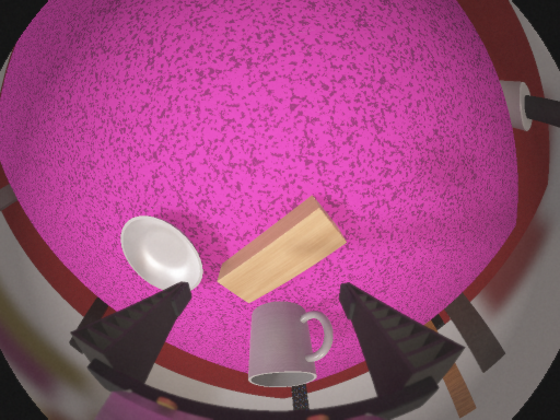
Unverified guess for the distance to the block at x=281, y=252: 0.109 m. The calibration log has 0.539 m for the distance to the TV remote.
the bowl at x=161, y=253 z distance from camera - 0.186 m
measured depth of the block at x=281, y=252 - 0.16 m
